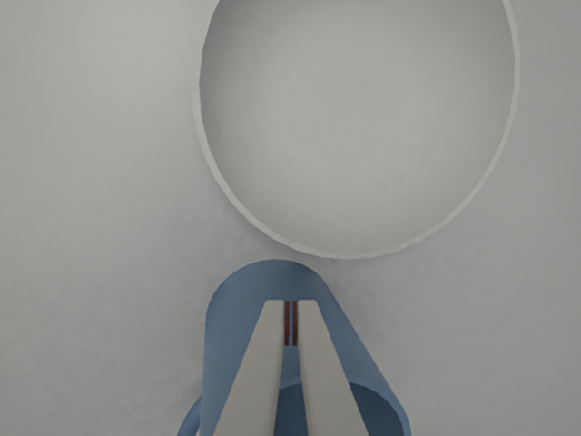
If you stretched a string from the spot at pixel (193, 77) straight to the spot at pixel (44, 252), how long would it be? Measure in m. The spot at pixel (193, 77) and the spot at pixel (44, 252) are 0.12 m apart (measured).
It comes to 0.12 m.
